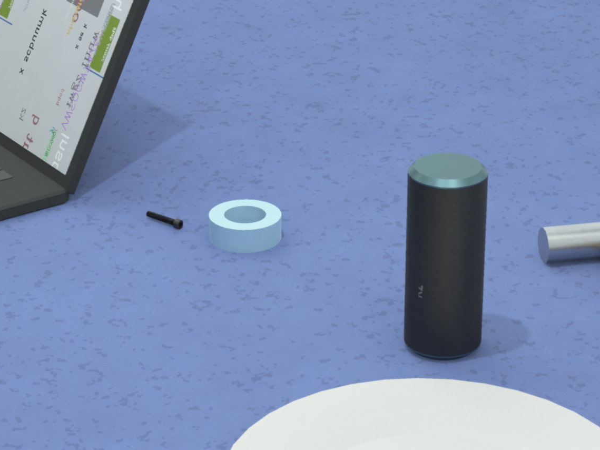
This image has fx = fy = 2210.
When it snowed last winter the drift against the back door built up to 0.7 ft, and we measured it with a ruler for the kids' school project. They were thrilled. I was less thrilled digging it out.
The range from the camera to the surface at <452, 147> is 6 ft.
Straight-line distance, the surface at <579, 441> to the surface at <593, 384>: 0.3 ft.
